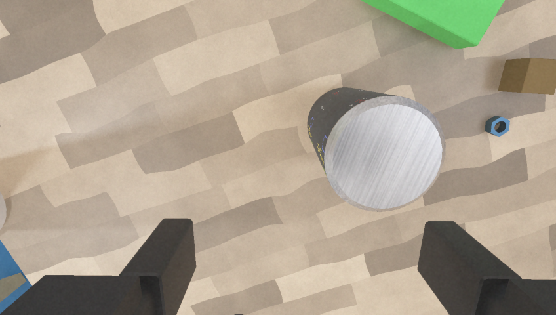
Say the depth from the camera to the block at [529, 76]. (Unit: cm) Roughly 23.1 cm
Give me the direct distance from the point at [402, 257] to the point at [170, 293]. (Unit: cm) Roughly 29.3 cm
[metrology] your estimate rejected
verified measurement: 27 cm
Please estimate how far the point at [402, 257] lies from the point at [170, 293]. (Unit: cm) 27 cm
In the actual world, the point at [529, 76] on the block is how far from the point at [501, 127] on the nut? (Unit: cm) Roughly 4.7 cm
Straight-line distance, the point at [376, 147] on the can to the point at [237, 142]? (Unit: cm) Roughly 14.3 cm
